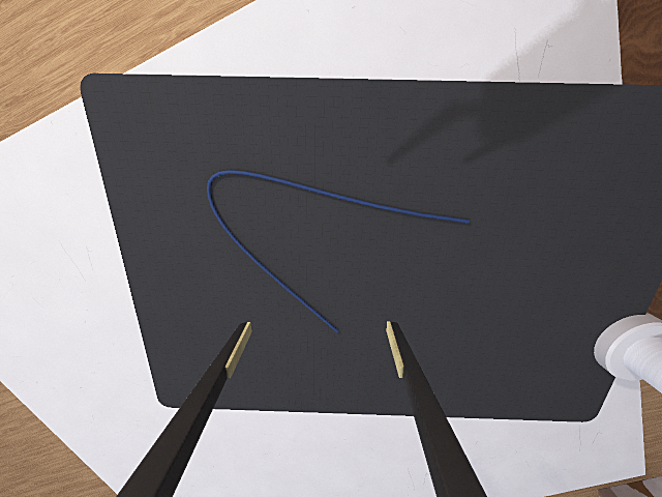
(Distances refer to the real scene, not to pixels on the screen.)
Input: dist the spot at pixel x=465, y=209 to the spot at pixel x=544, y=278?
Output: 13.7 cm.
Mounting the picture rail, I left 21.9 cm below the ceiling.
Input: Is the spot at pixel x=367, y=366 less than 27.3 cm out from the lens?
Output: No.
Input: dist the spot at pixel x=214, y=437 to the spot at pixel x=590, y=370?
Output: 56.6 cm.
